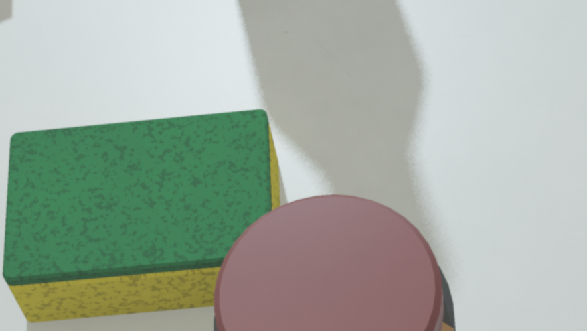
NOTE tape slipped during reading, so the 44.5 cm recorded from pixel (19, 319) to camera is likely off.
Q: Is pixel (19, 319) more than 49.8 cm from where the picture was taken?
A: Yep.
